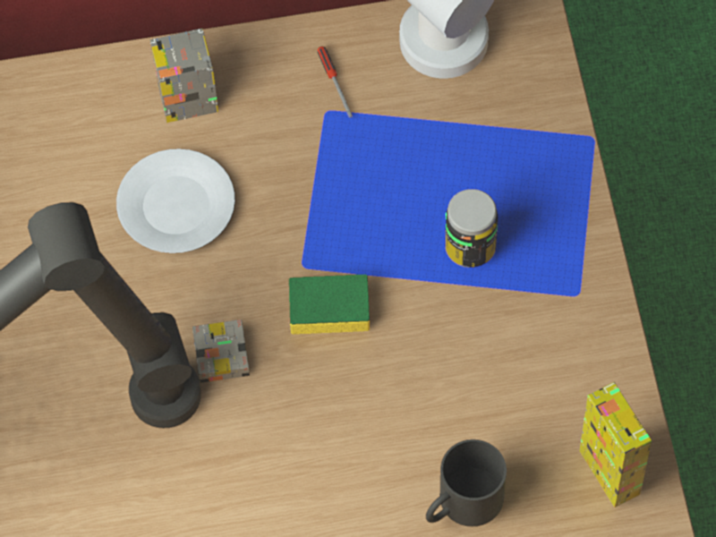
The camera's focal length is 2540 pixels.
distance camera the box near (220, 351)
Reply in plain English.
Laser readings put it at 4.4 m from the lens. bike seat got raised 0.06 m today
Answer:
The distance between the lens and the box near (220, 351) is 4.4 m.
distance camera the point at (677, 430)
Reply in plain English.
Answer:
Relative to the camera, the point at (677, 430) sits at a depth of 5.5 m.
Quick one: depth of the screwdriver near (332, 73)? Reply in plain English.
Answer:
The camera sees the screwdriver near (332, 73) at a depth of 4.67 m.
